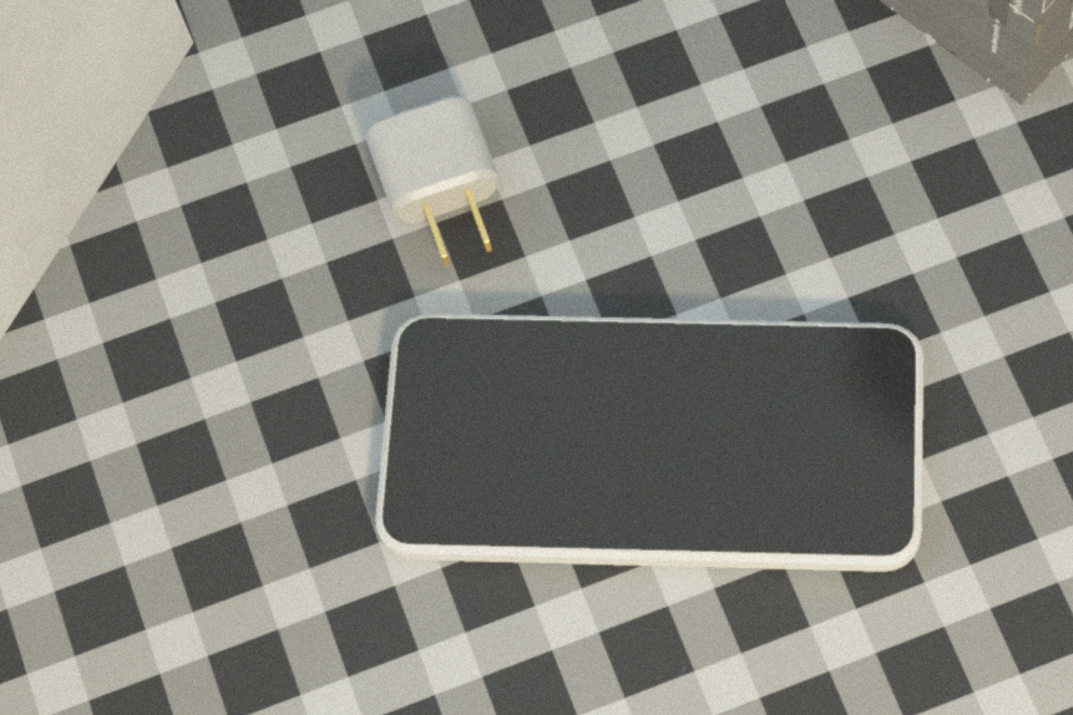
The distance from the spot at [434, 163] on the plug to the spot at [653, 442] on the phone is 10.5cm.
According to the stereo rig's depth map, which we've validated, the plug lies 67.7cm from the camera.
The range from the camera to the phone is 65.5cm.
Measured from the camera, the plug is 67.7cm away.
